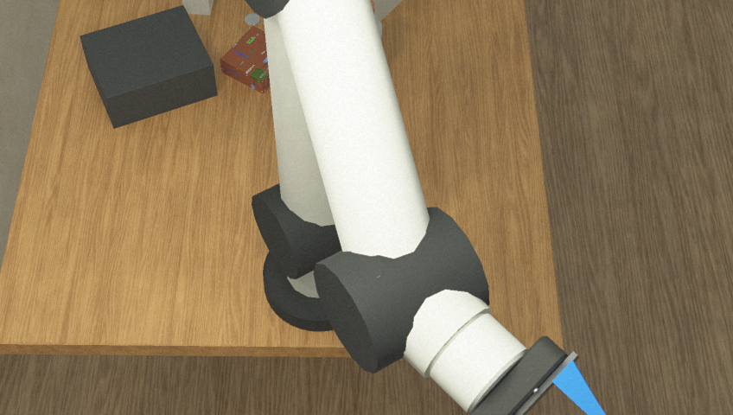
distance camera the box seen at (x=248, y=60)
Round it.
About 158 cm from the camera.
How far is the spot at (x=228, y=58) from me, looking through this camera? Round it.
The depth is 159 cm.
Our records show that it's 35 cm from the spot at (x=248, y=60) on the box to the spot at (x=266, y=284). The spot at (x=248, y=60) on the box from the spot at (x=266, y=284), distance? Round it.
It comes to 35 cm.
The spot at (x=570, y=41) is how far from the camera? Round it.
It's 254 cm away.
